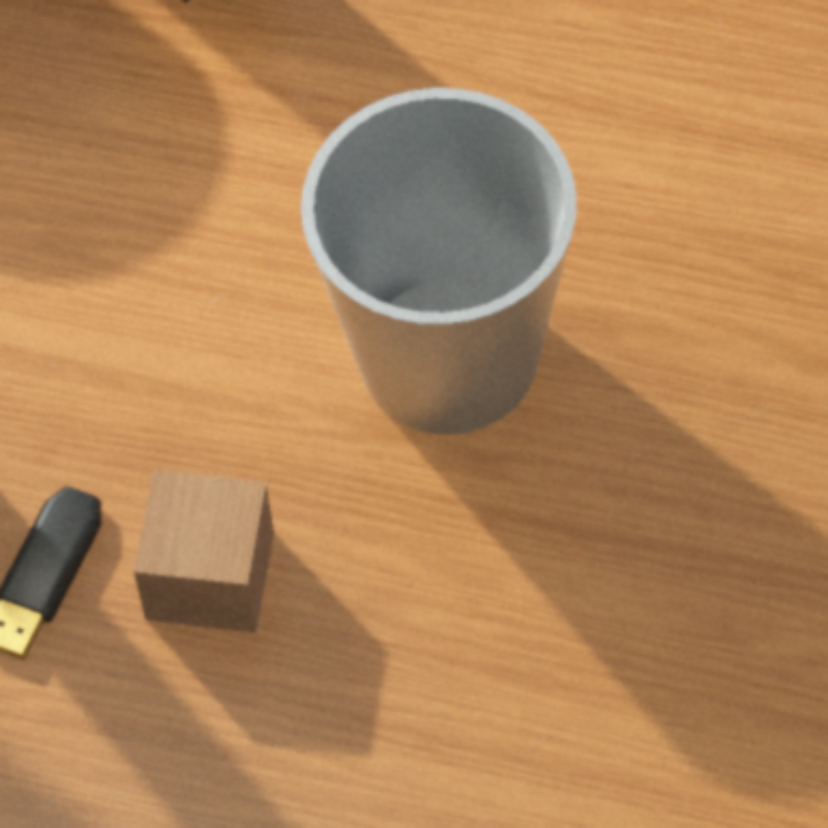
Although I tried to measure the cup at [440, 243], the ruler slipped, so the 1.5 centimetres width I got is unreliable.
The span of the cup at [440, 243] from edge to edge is 6.5 centimetres.
